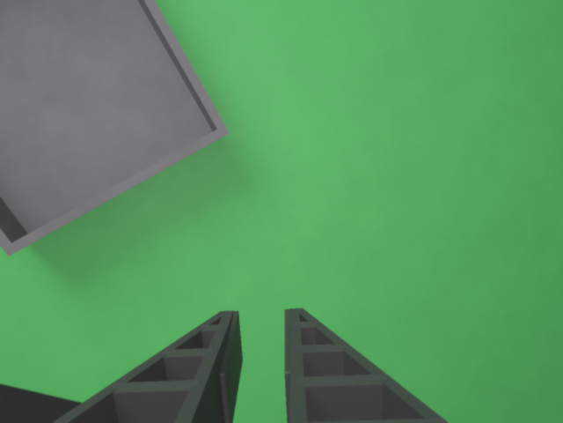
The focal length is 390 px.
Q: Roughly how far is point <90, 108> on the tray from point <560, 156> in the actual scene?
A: The distance from point <90, 108> on the tray to point <560, 156> is 0.52 meters.
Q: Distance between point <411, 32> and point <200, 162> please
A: The vector from point <411, 32> to point <200, 162> has a length of 0.255 meters.
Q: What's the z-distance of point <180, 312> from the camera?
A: The z-distance from the camera to point <180, 312> is 0.378 meters.
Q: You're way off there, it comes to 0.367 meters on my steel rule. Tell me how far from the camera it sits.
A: The distance from the camera to point <180, 312> is 0.367 meters.
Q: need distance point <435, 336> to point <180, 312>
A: Taking depth into account, point <435, 336> and point <180, 312> are 0.282 meters apart.
